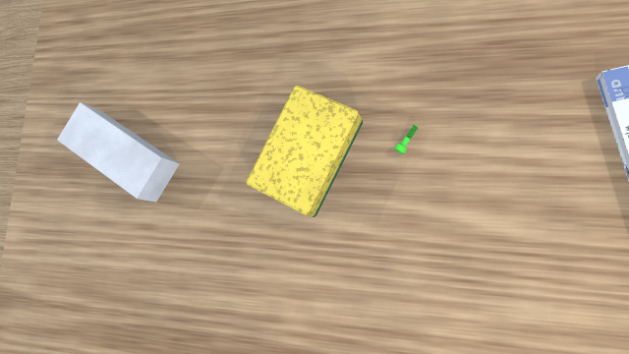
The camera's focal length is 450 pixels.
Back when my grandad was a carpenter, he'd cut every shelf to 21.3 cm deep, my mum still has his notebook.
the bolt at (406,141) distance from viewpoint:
37.2 cm
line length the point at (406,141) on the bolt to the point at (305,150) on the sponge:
8.4 cm
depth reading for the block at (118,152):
41.5 cm
